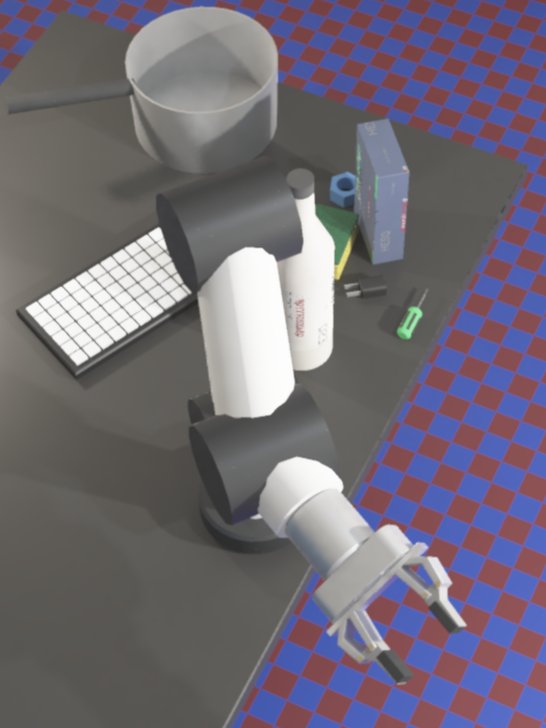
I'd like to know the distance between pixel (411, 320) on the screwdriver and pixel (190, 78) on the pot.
about 0.52m
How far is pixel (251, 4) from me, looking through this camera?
about 3.27m
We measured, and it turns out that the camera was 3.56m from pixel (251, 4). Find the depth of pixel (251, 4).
3.56m
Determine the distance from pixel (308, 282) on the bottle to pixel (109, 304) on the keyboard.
about 0.33m
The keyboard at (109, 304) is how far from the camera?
about 2.23m
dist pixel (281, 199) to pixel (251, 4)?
about 2.02m
